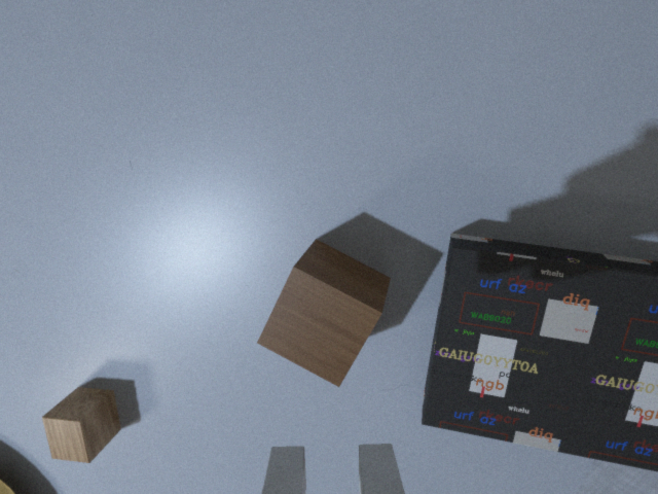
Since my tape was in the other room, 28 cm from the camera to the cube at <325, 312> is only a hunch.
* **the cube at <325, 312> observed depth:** 20.7 cm.
